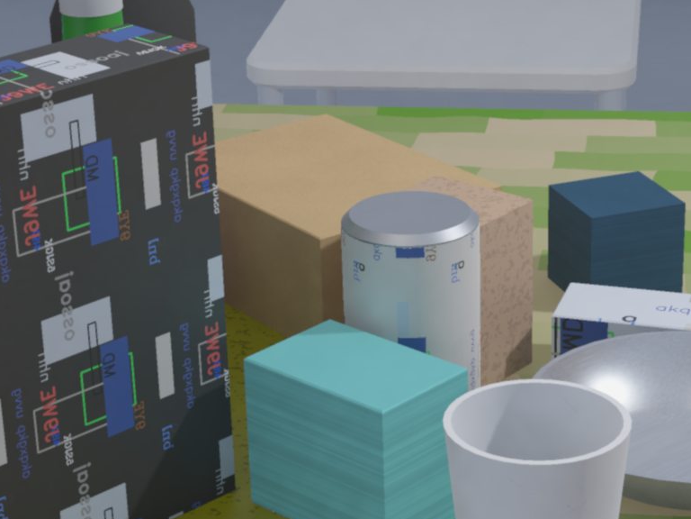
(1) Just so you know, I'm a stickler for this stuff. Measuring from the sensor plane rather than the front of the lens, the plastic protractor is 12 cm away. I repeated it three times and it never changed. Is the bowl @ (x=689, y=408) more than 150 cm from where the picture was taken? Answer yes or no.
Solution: no
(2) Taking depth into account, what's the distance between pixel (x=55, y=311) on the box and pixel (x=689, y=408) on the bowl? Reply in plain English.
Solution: Roughly 34 cm.
